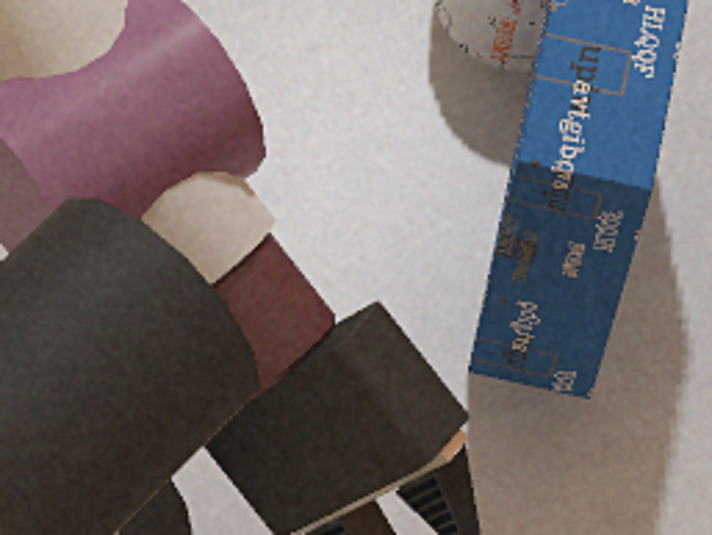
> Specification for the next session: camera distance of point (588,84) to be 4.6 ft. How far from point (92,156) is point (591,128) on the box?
approx. 0.8 ft
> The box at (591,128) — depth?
approx. 5.9 ft
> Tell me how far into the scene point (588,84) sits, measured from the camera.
approx. 5.9 ft
